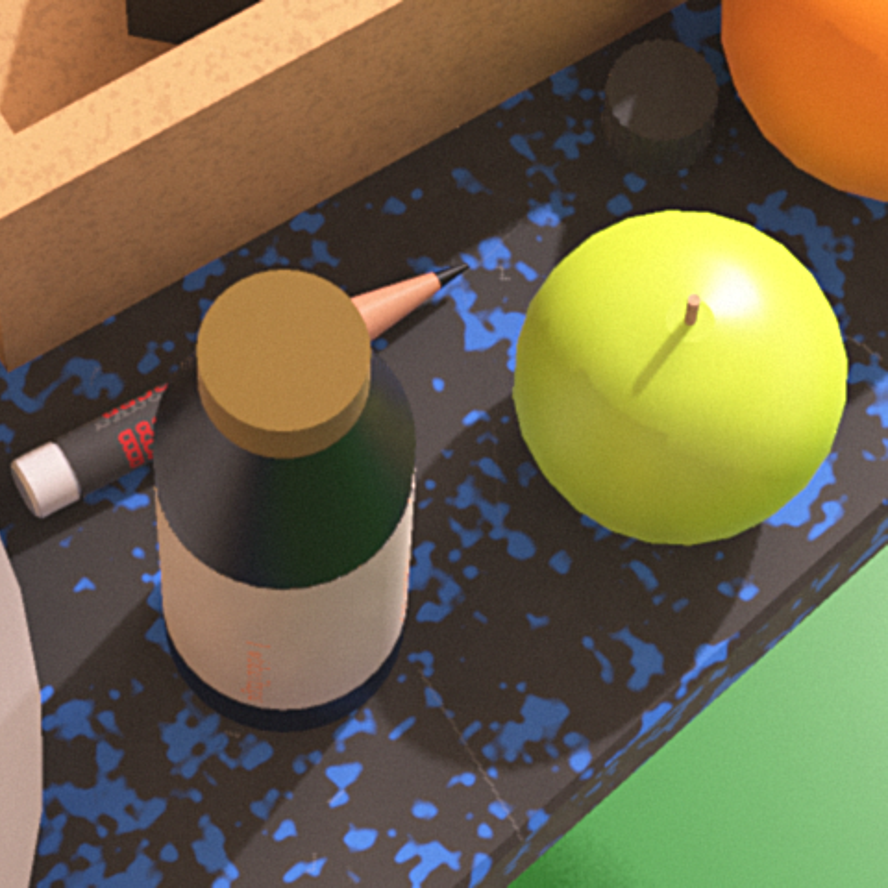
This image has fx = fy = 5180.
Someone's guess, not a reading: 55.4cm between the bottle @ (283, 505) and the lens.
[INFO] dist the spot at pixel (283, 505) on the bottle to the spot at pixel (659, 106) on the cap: 17.2cm.
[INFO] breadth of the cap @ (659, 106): 2.2cm.
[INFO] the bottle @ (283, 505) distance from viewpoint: 91.3cm.
